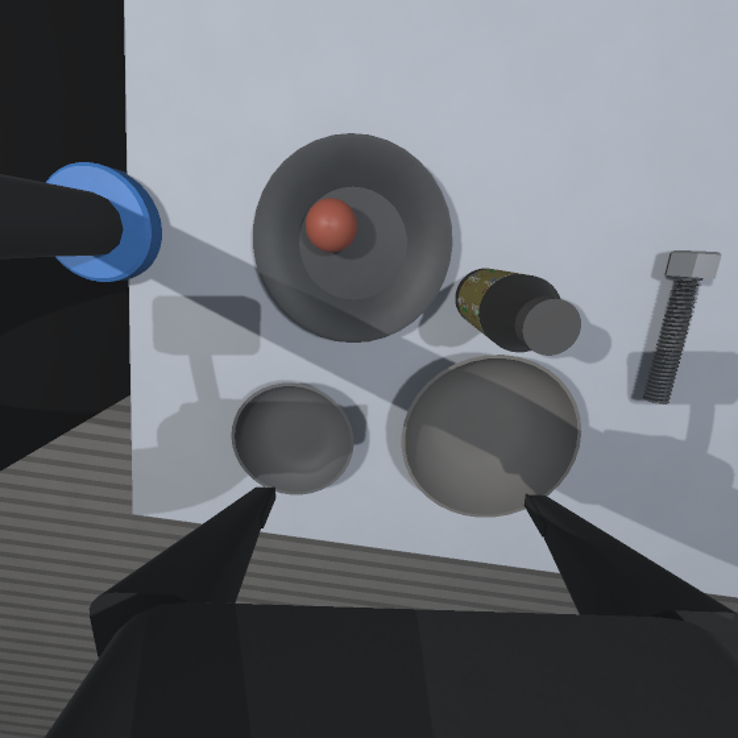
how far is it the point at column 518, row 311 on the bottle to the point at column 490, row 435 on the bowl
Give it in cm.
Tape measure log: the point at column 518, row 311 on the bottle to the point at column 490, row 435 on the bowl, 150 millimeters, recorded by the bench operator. As the crow flies, the point at column 518, row 311 on the bottle to the point at column 490, row 435 on the bowl is 15 cm.
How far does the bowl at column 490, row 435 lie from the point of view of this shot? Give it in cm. The bowl at column 490, row 435 sits 31.3 cm from the camera.
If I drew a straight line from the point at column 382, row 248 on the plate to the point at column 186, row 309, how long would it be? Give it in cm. Straight-line distance, the point at column 382, row 248 on the plate to the point at column 186, row 309: 14.6 cm.
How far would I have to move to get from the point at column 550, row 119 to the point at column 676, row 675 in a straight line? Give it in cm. The point at column 550, row 119 and the point at column 676, row 675 are 29.1 cm apart.
